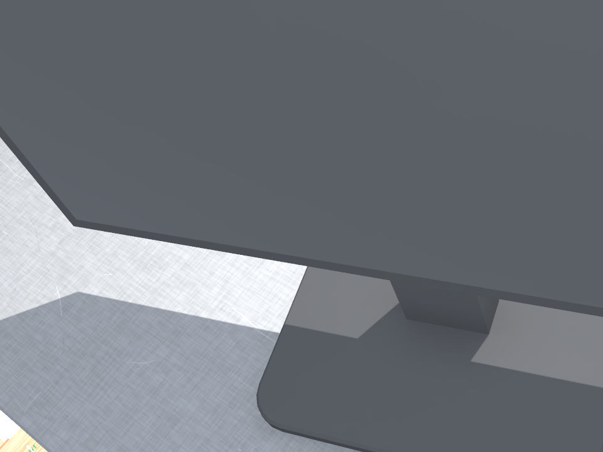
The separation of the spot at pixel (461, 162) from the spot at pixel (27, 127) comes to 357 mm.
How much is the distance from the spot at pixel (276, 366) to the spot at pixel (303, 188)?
223 mm
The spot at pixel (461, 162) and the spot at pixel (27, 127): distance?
357 mm
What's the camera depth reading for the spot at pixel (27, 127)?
That's 804 mm.
